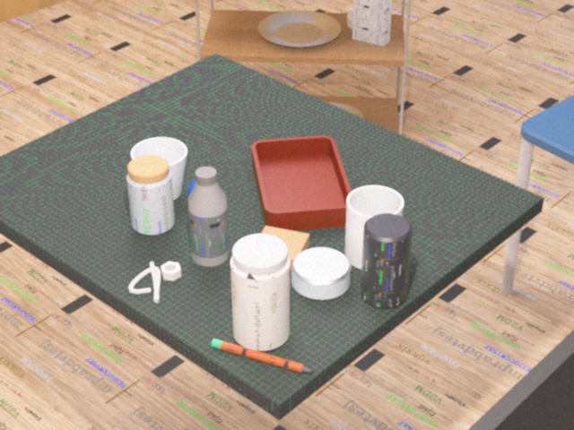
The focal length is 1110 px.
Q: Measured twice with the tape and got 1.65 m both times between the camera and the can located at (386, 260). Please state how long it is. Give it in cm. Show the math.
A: Distance from the camera ≈ 165.0 cm (your figure)
Opposite edges: (383, 307), (388, 213)
Span in the image = √((388 − 383)² + (307 − 213)²) = 94 px
True span = distance from the camera × span in the image ÷ focal length = 165.0 × 94 ÷ 1110 = 14.0 cm
